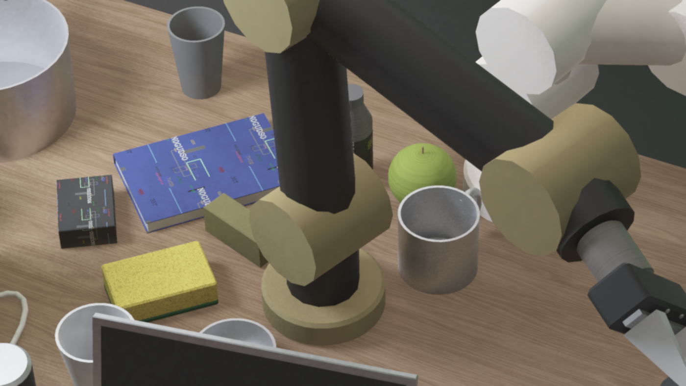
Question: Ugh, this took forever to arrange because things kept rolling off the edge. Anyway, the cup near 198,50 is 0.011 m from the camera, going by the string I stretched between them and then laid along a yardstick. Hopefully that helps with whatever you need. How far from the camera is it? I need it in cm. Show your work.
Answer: 0.011 m can't be right, so I'll go by the picture.
True size ~ 6.1 cm
Endpoints: (173, 52), (222, 52)
Apparent size = 222 - 173 = 49 px
Focal length ~ 2010 px
Depth = focal length * true size / apparent size = 2010 * 6.1 / 49 = 250.2 cm
